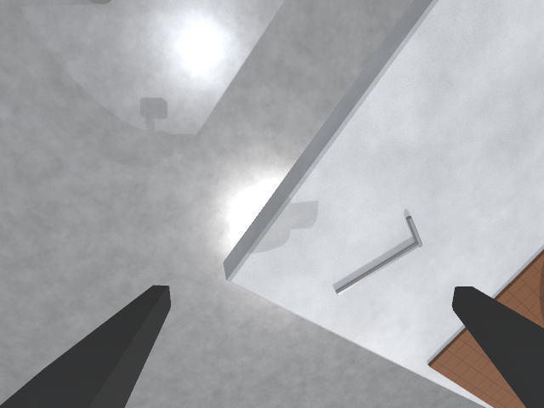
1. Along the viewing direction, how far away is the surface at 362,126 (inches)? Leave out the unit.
8.2
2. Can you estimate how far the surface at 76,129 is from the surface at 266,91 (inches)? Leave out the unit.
22.5
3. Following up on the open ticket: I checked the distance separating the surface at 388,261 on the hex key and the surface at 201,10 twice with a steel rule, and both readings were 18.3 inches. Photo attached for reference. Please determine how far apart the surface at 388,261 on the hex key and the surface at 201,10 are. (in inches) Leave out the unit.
18.3
